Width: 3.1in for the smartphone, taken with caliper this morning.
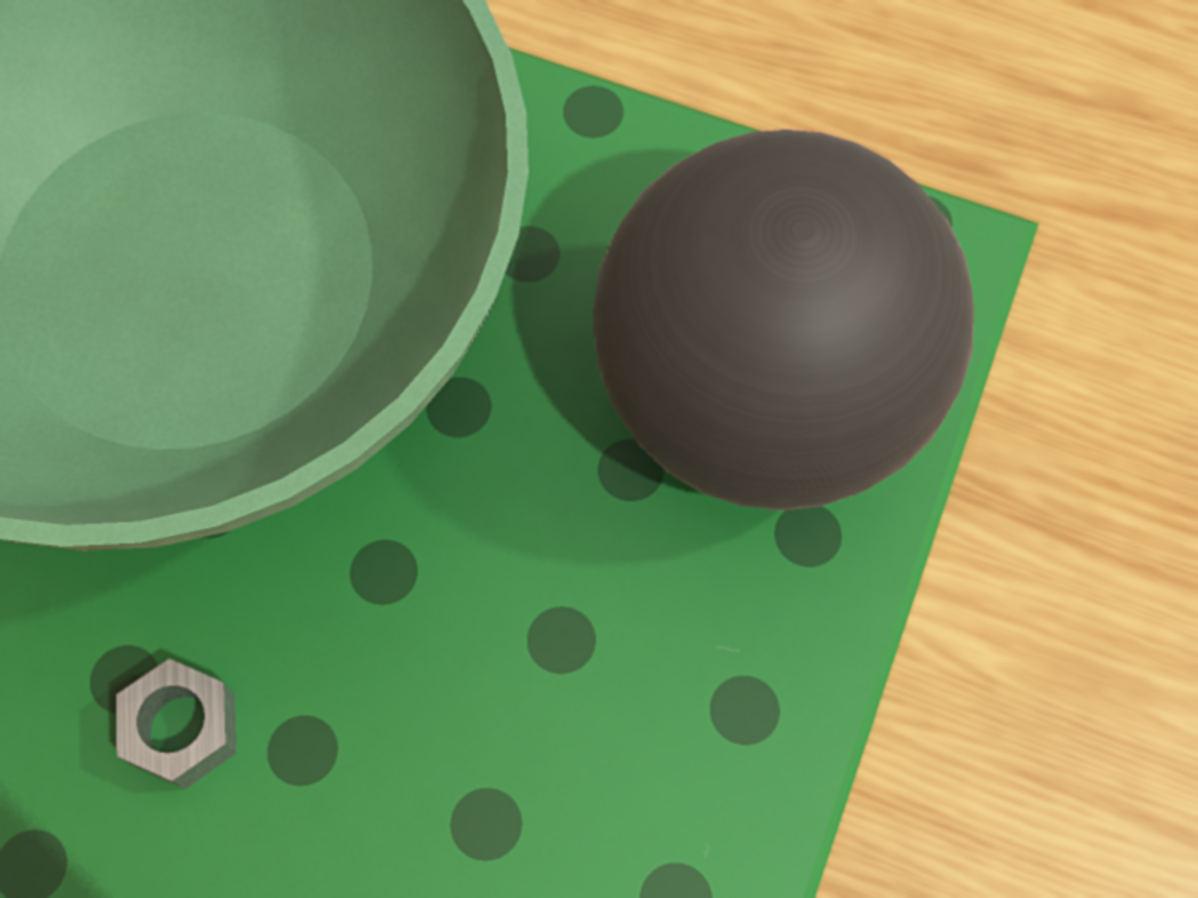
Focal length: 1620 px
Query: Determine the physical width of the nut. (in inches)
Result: About 0.8in.
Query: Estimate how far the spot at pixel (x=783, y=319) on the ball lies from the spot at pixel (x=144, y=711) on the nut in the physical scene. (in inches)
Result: About 4.5in.
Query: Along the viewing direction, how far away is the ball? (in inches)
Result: About 8.5in.
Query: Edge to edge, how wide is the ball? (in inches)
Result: About 2.1in.
